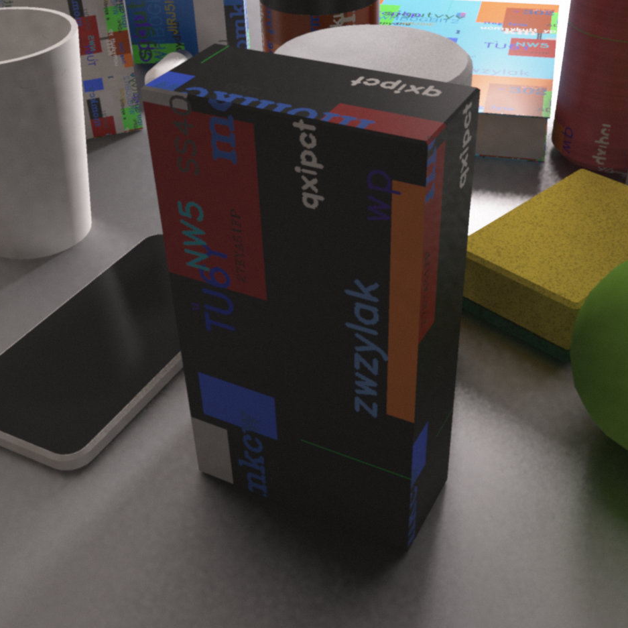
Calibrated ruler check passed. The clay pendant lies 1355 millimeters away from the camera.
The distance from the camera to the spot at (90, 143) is 580 millimeters.
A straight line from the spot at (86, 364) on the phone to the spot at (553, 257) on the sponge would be 212 millimeters long.
